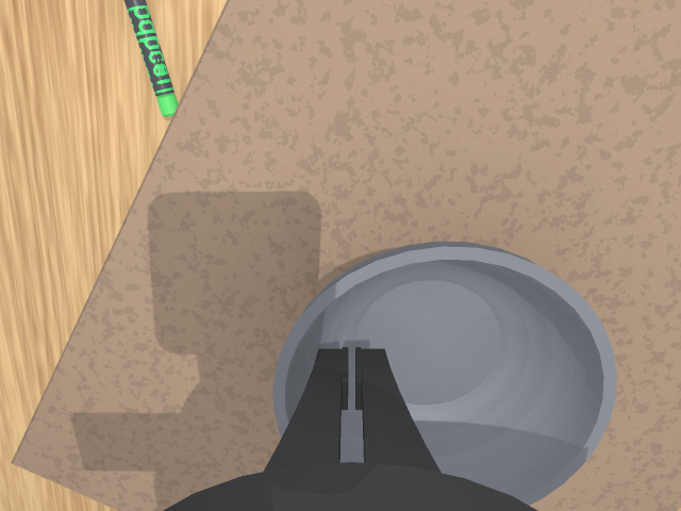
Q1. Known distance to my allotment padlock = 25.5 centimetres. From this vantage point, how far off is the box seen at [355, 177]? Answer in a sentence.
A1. The box seen at [355, 177] has a depth from the camera of 13.1 centimetres.

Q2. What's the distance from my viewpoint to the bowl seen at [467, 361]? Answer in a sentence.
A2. The distance from the camera to the bowl seen at [467, 361] is 14.7 centimetres.

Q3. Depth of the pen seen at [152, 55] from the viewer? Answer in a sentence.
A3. In camera coordinates, the pen seen at [152, 55] has a depth of 19.7 centimetres.

